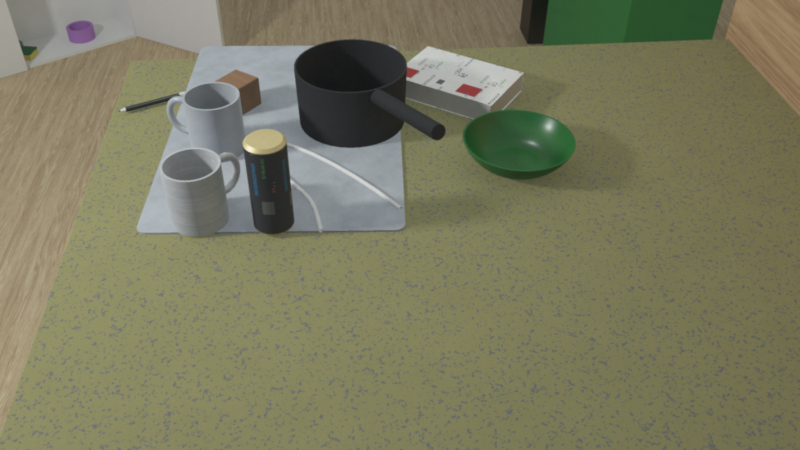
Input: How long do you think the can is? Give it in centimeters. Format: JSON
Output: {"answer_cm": 13.9}
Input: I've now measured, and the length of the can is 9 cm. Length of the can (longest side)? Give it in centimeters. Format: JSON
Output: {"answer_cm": 9}
